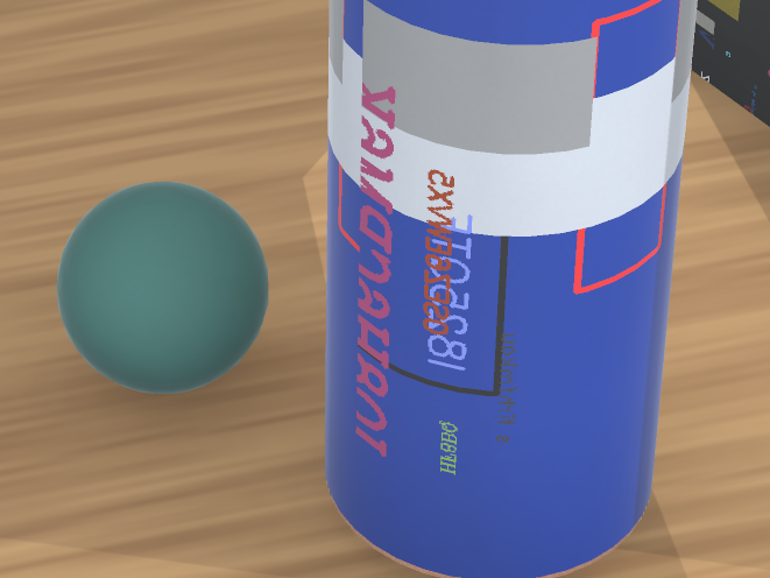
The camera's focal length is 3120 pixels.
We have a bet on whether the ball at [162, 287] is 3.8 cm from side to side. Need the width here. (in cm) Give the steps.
Distance from the camera ~ 51.8 cm
Edges: (57, 287), (267, 287)
Apparent size = 267 - 57 = 210 px
True size = distance from the camera * apparent size / focal length = 51.8 * 210 / 3120 = 3.5 cm
